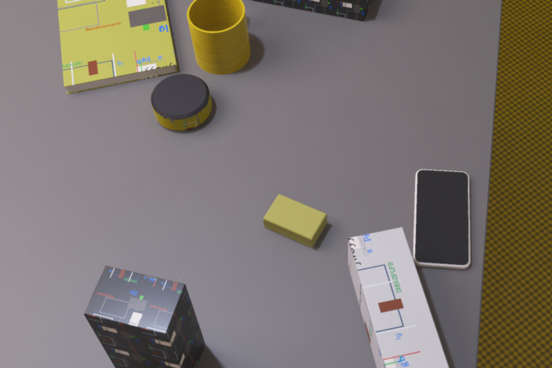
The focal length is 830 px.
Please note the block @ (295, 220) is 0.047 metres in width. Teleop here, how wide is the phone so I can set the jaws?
0.07 metres
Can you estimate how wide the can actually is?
0.083 metres
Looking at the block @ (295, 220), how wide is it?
0.047 metres
